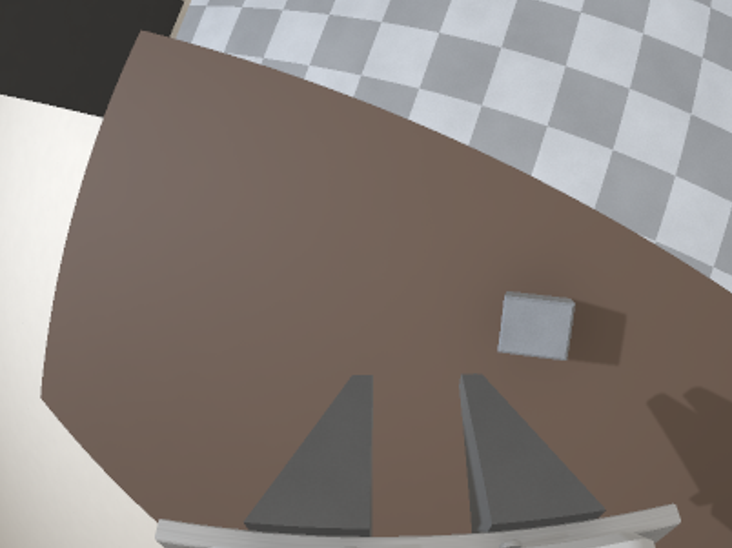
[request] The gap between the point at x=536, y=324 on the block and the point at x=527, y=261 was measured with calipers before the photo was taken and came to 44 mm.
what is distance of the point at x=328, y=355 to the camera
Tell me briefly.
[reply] 293 mm from the camera.
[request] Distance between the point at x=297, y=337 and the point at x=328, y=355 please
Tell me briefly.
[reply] Straight line: 25 mm.
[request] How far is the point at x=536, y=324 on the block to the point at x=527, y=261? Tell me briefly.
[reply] It's 44 mm, as stated.
